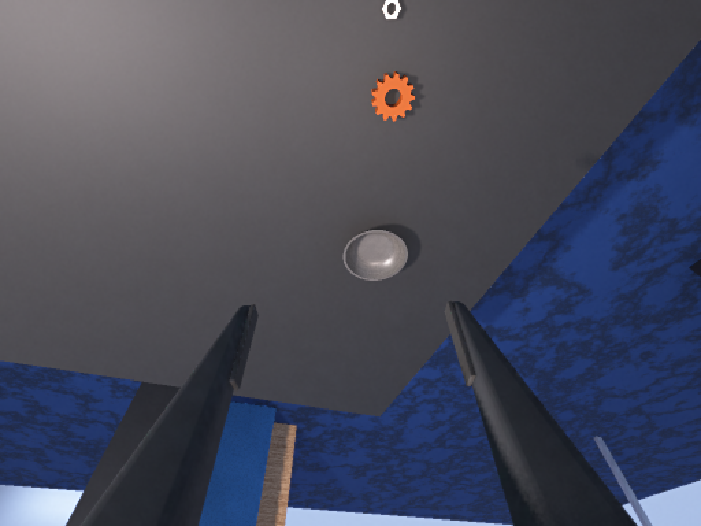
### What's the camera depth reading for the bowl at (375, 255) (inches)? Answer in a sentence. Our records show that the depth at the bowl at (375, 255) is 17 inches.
Along the camera's viewing axis, the bowl at (375, 255) is 17 inches out.

